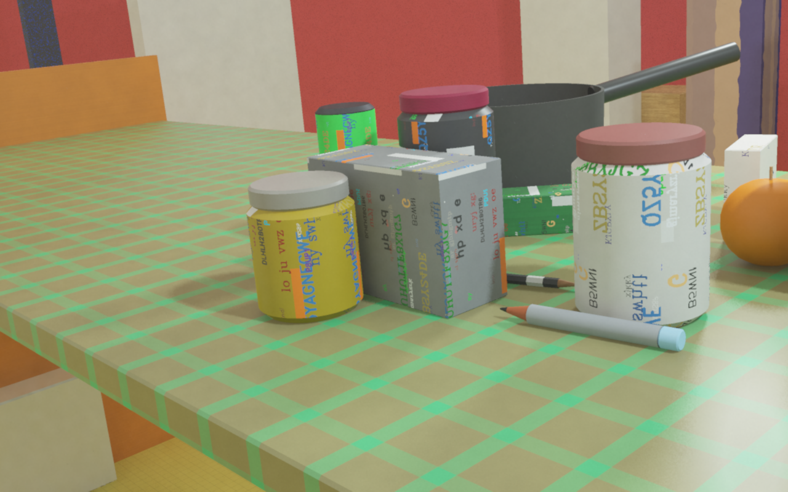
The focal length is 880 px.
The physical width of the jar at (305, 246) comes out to 3 inches.
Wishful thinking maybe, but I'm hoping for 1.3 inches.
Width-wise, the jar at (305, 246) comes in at 3 inches.
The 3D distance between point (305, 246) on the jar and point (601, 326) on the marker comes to 8.2 inches.
